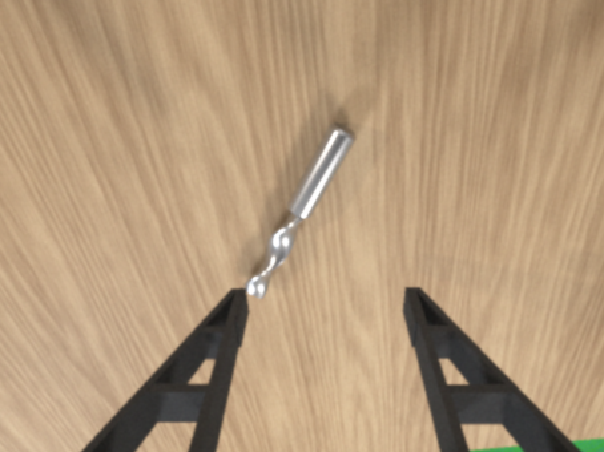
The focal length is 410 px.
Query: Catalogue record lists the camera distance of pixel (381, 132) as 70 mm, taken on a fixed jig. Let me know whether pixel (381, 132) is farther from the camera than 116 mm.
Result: no
